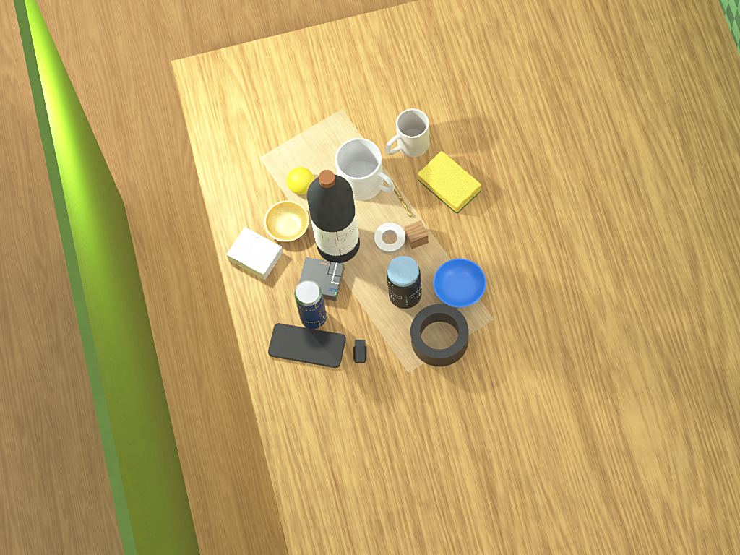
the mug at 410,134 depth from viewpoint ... 3.66 m
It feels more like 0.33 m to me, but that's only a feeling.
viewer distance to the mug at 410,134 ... 3.66 m
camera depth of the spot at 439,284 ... 3.52 m
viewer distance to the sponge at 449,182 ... 3.58 m
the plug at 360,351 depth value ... 3.47 m
